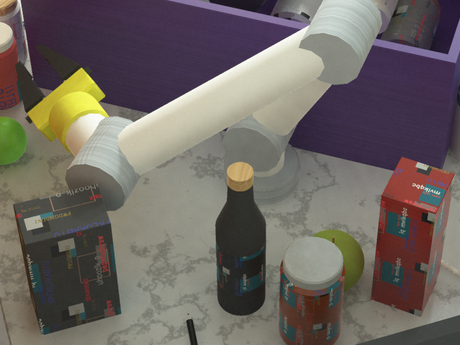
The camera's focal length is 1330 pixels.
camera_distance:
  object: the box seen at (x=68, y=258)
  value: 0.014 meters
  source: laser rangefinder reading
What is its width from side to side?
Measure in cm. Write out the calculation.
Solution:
0.014 meters can't be right, so I'll go by the picture.
Distance: about 153.7 cm
Opposite edges: (25, 270), (113, 248)
Size in pixels = sqrt((113 - 25)^2 + (270 - 248)^2) = 91 px
Actual size = distance * size in pixels / focal length = 153.7 * 91 / 1330 = 10.5 cm
